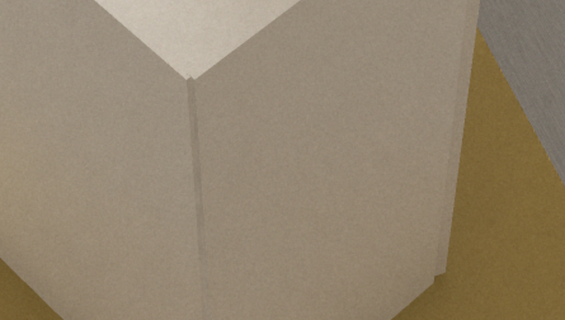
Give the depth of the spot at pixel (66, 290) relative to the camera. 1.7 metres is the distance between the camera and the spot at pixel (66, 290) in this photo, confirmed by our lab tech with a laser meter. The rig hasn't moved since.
1.7 metres.

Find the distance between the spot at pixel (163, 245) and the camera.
~1.44 metres.

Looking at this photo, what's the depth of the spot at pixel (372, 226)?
~1.59 metres.

